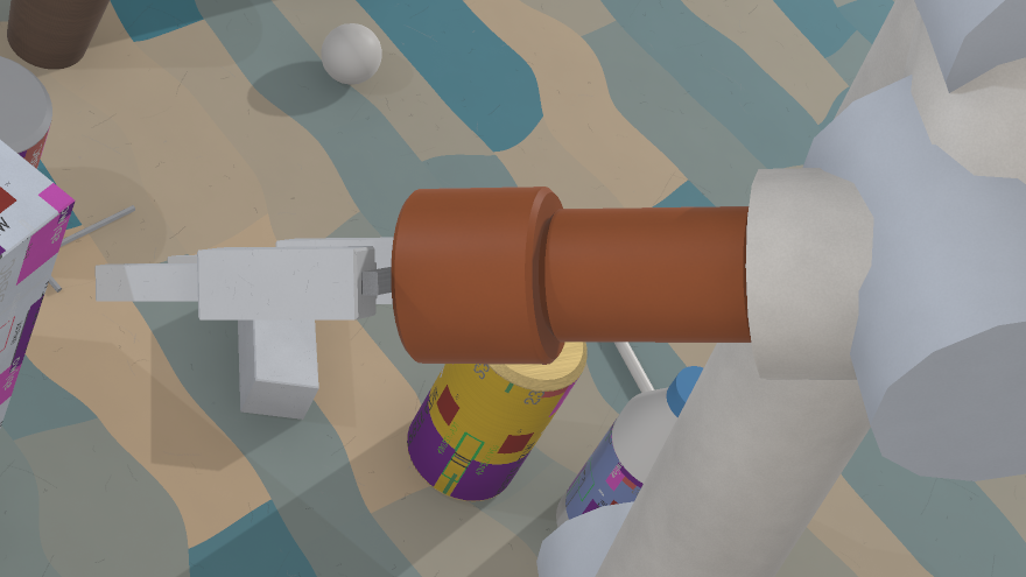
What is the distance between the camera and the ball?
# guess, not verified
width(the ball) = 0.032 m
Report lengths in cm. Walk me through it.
Physical span: about 3.9 cm
Opposite edges: (321, 53), (381, 53)
Span in pixels = 381 - 321 = 60 px
Focal length: about 2190 px
Depth = focal length * physical span / span in pixels = 2190 * 3.9 / 60 = 142.3 cm
